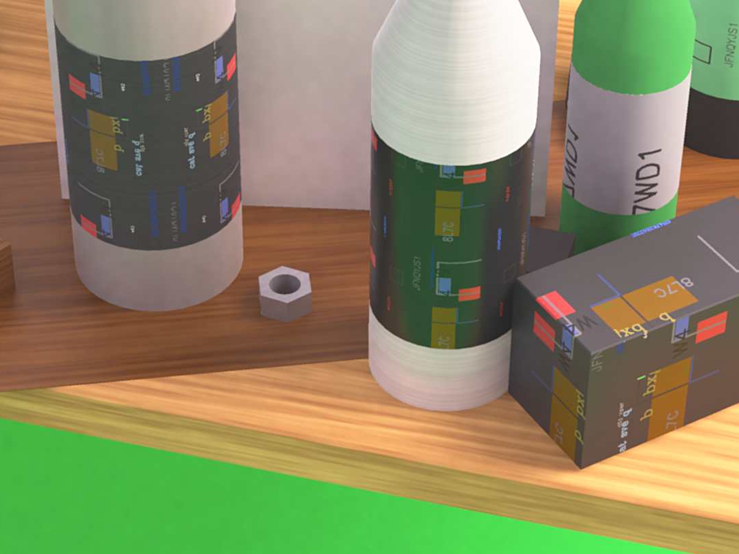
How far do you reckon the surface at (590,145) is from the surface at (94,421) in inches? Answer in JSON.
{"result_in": 11.2}
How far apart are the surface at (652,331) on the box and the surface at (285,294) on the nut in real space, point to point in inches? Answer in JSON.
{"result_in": 8.6}
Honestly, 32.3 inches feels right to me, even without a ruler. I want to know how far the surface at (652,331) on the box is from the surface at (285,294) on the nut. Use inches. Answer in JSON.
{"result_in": 8.6}
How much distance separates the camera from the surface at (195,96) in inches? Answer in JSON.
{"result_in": 47}
